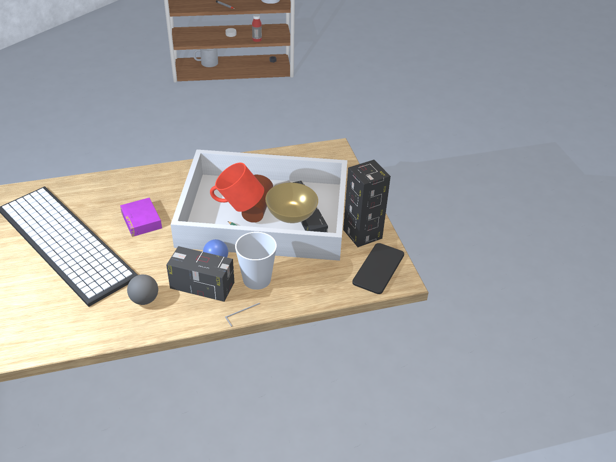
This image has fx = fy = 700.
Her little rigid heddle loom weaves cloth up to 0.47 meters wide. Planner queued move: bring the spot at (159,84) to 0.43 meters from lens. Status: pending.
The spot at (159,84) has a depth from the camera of 3.38 meters.
